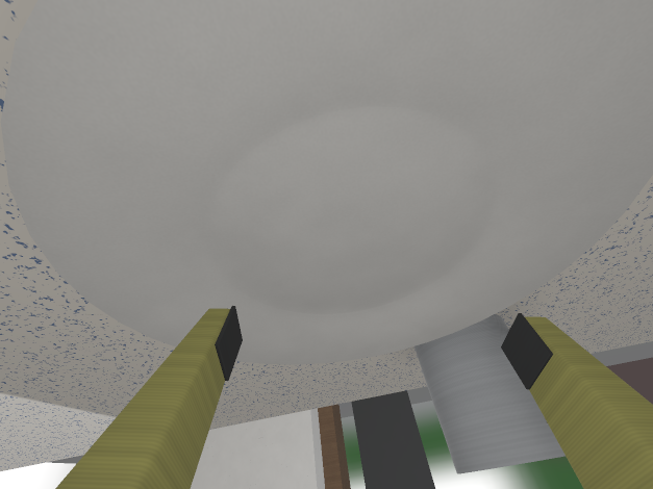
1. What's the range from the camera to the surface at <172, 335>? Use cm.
The depth at the surface at <172, 335> is 13.7 cm.
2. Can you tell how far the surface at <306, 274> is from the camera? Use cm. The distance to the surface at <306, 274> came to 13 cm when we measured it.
The distance from the camera to the surface at <306, 274> is 13 cm.
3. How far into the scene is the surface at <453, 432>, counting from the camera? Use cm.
Seen from the camera, the surface at <453, 432> lies at a depth of 17.3 cm.
